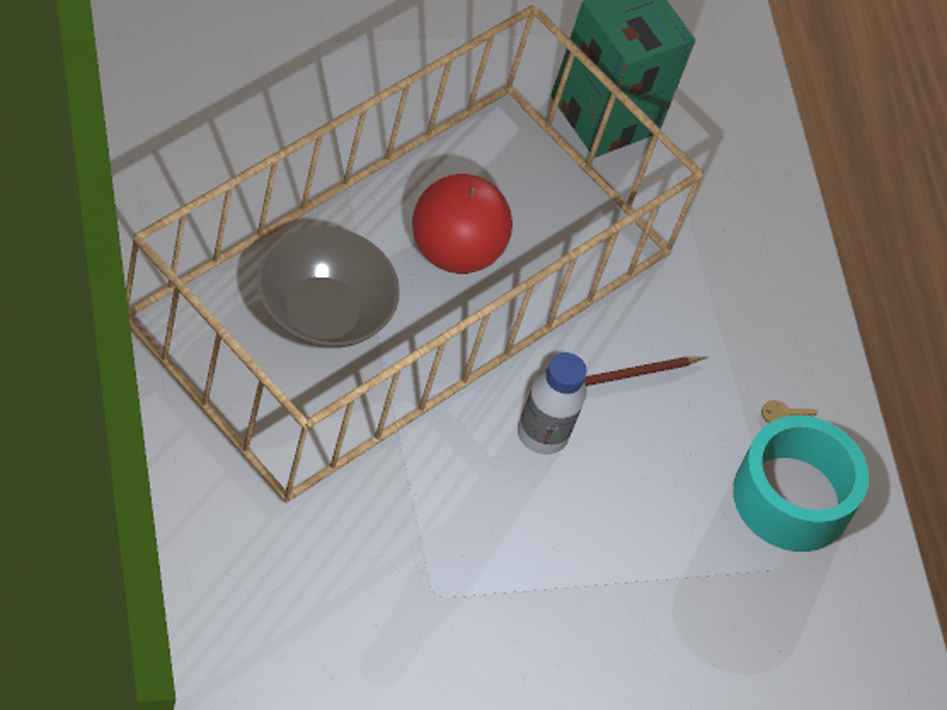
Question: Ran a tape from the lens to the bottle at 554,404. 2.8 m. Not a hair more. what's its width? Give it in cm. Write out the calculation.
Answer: Distance ≈ 280.0 cm (your figure)
Opposite edges: (530, 393), (578, 412)
Apparent size = sqrt((578 - 530)^2 + (412 - 393)^2) = 52 px
Focal length ≈ 2910 px
Physical size = distance * apparent size / focal length = 280.0 * 52 / 2910 = 5.0 cm
